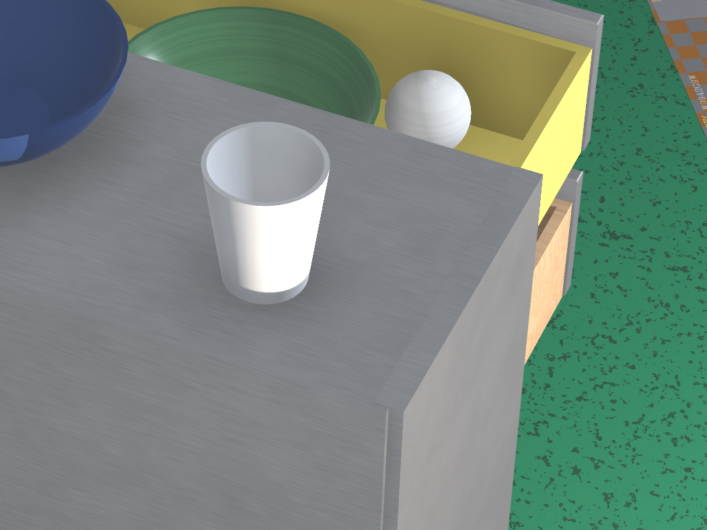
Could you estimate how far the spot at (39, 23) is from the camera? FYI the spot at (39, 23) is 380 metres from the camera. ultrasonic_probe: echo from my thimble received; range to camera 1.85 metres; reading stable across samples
About 1.59 metres, going by the photo. Is 380 metres a typo?
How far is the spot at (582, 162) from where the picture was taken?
2.35 metres.
